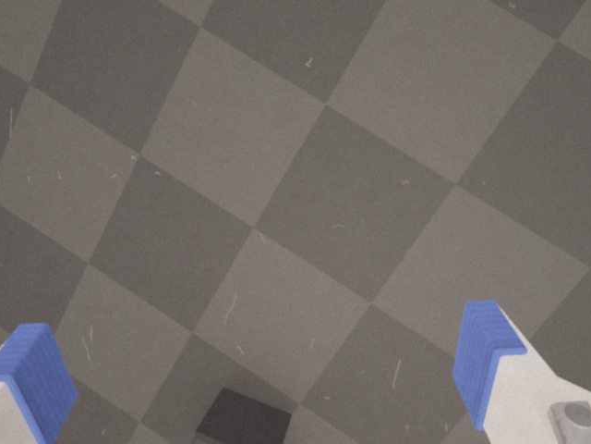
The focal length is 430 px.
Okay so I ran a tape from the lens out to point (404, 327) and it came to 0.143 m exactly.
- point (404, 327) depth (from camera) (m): 0.143
